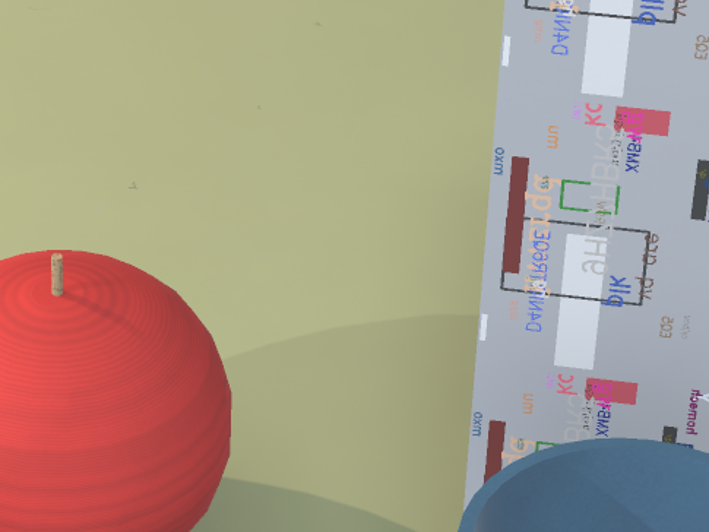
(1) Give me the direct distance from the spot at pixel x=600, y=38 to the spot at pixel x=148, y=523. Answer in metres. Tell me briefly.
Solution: About 0.16 m, straight-line.
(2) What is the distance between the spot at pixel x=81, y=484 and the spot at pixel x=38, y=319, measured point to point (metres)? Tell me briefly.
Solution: About 0.04 m apart.
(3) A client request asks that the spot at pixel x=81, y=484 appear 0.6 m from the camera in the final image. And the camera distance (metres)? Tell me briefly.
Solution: Somewhere near 0.65 m.
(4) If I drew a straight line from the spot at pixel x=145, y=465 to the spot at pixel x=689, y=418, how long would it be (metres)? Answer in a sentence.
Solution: The distance is about 0.12 m.
